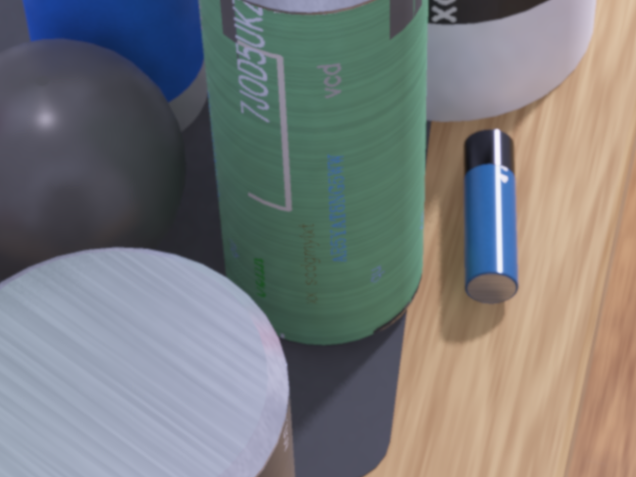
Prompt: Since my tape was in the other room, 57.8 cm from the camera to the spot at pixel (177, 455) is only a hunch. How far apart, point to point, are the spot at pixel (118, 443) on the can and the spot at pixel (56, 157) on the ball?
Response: ~12.8 cm

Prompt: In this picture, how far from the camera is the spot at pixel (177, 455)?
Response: About 43.1 cm from the camera.

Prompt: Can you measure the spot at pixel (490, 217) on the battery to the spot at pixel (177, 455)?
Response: 18 cm

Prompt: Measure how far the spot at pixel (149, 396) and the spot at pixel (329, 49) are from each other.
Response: It comes to 9.4 cm.

